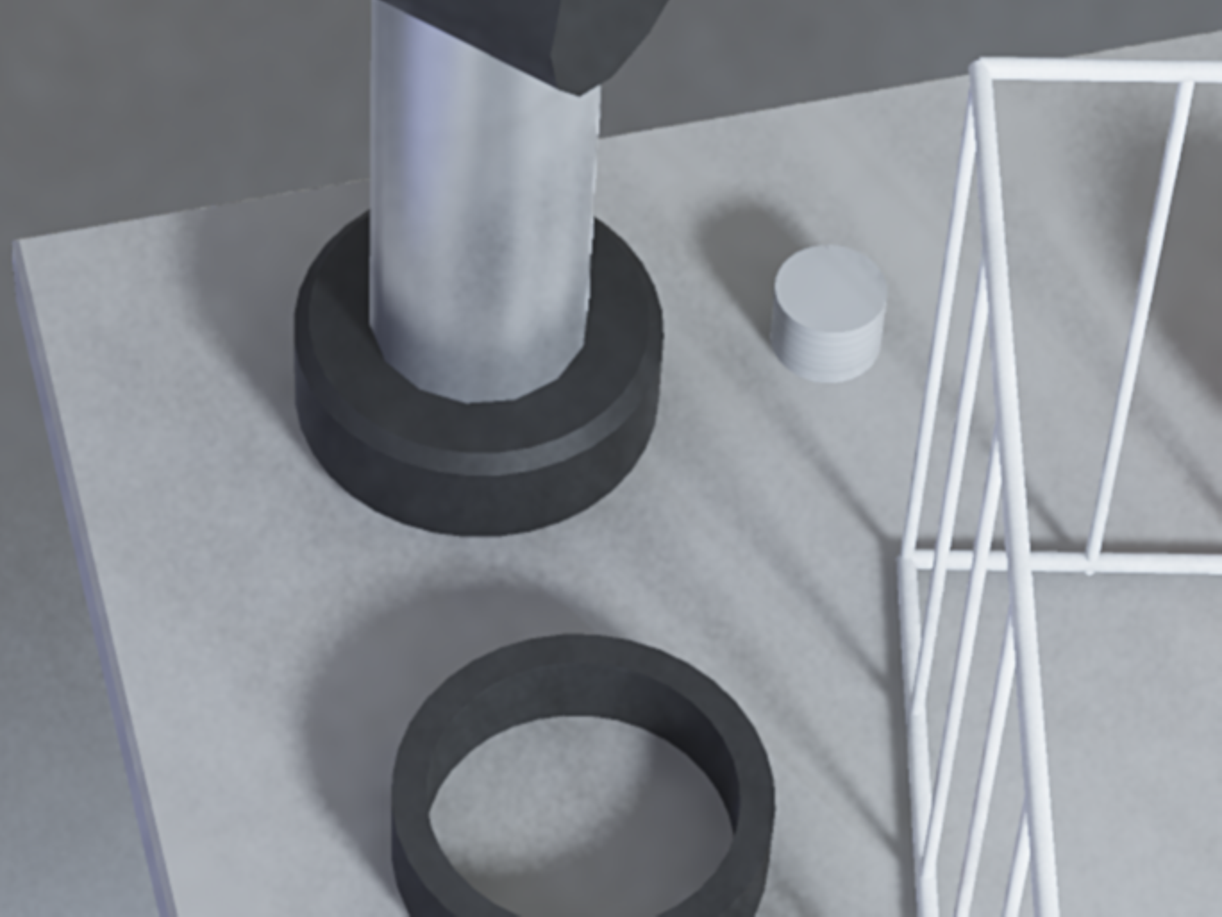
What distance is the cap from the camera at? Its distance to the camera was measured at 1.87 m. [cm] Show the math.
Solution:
Depth: about 187.0 cm (given)
Answer: 187.0 cm
